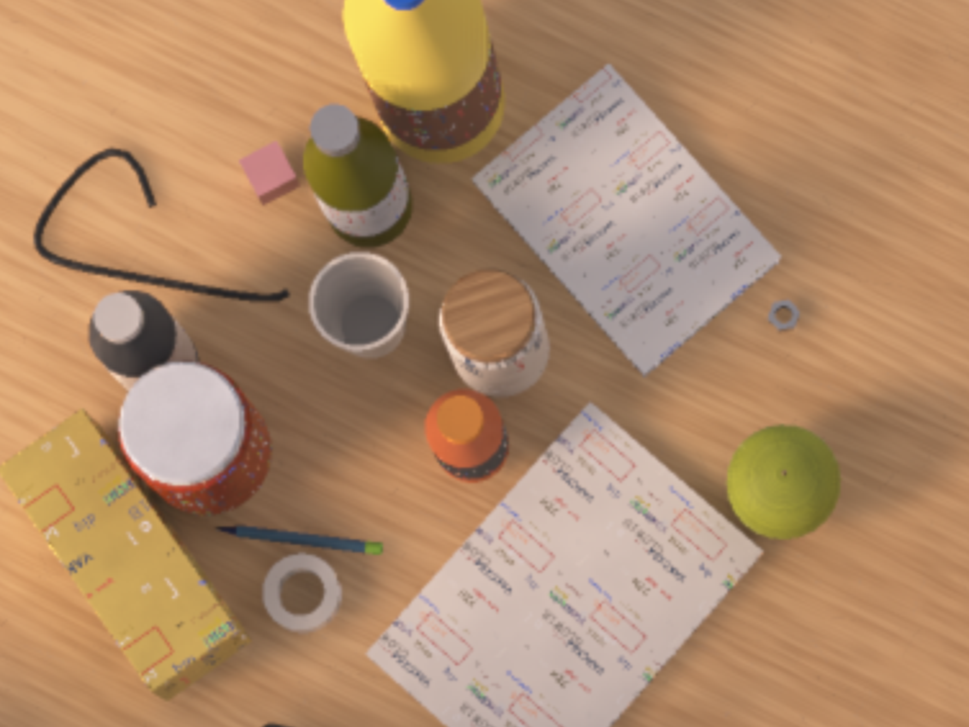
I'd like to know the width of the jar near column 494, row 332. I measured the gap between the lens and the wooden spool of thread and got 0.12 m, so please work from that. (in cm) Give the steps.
Depth ≈ 252.8 cm
Opposite edges: (450, 354), (537, 311)
Apparent size = √((537 - 450)² + (354 - 311)²) = 97 px
Focal length ≈ 3900 px
True size = depth × apparent size / focal length = 252.8 × 97 / 3900 = 6.3 cm
